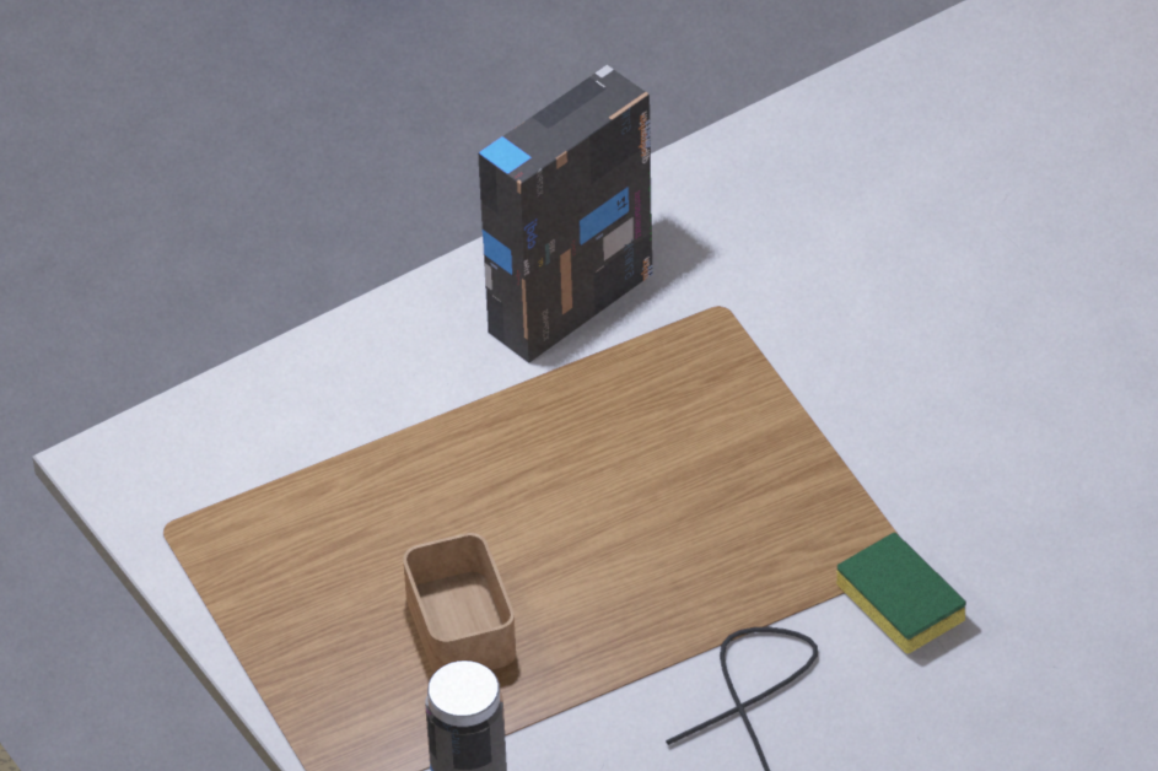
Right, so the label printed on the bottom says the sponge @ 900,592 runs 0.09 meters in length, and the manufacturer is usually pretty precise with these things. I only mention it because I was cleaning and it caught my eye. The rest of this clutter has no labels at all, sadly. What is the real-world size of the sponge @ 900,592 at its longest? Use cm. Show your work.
Physical size ≈ 9.0 cm, as given
No estimate is needed, so the answer is 9.0 cm.
